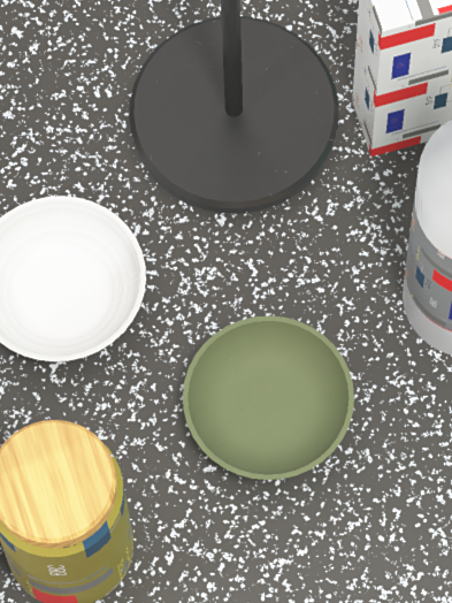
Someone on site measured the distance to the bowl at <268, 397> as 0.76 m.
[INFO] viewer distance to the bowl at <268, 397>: 0.76 m
